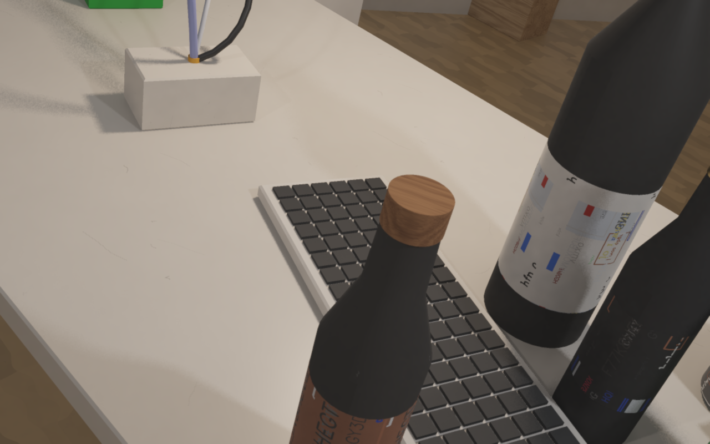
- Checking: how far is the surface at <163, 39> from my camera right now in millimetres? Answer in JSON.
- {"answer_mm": 907}
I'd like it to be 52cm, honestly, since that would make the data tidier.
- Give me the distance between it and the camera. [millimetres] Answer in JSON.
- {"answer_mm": 907}
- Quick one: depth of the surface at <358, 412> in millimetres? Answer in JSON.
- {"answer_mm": 365}
